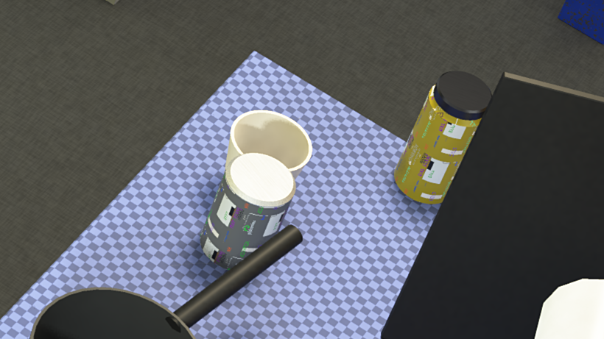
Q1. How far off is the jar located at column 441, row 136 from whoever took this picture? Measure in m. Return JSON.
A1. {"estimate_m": 3.09}

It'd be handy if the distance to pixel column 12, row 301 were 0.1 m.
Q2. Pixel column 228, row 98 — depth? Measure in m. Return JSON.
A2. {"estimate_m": 3.19}

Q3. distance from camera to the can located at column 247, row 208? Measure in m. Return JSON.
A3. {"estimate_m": 2.94}

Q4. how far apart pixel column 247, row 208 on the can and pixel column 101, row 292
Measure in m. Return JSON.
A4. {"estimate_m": 0.2}

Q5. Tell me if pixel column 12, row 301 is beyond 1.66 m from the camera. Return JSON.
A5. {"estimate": true}

